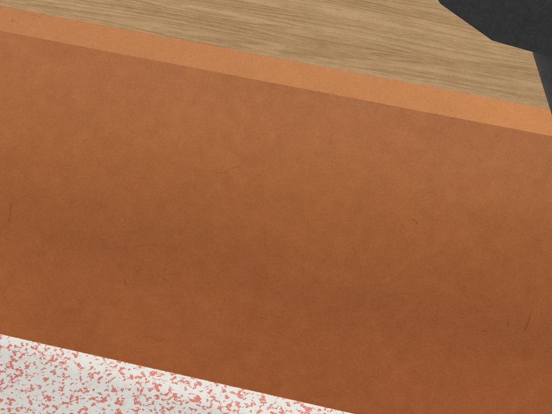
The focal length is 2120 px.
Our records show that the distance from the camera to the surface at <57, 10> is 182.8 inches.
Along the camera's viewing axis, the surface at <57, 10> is 182.8 inches out.
